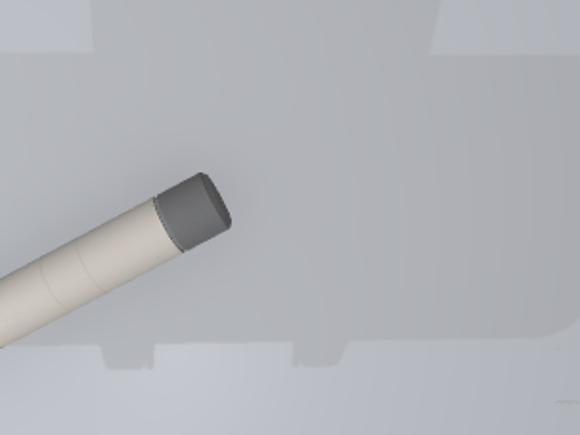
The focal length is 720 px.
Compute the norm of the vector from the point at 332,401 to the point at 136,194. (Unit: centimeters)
approx. 6.8 centimeters
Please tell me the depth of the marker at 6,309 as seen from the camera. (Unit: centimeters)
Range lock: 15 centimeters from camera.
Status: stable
15 centimeters
